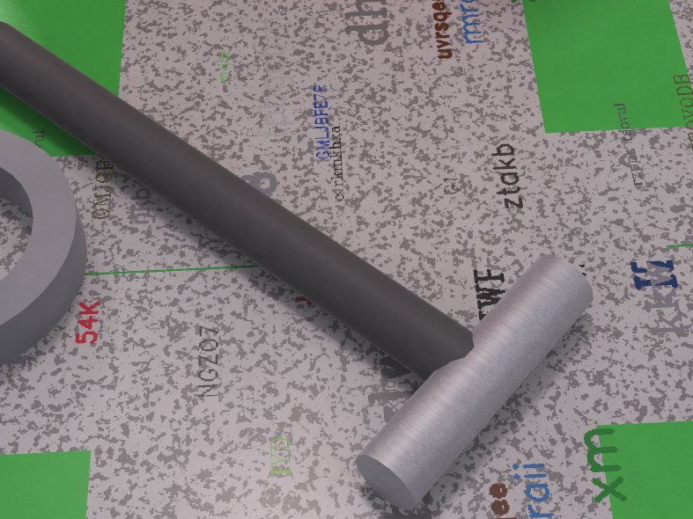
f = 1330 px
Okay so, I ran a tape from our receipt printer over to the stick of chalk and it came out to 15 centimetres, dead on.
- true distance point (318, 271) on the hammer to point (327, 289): 0.8 centimetres.
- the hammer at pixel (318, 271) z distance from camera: 50.7 centimetres.
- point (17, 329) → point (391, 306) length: 14.2 centimetres.
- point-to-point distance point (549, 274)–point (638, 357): 4.9 centimetres.
